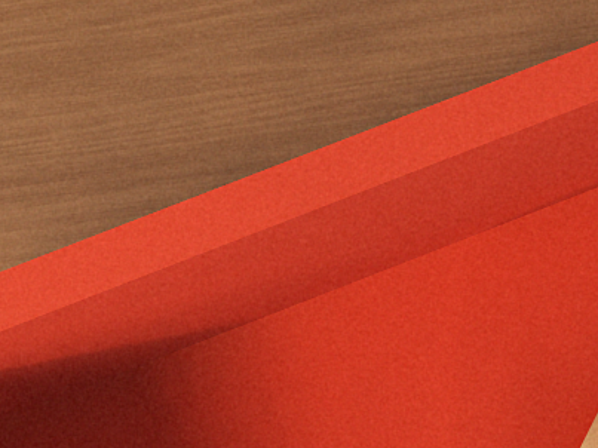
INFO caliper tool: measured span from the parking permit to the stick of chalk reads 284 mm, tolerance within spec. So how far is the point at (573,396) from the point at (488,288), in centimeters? Approx. 3.1 cm.
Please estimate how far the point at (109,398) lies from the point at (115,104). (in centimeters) Approx. 6.7 cm.
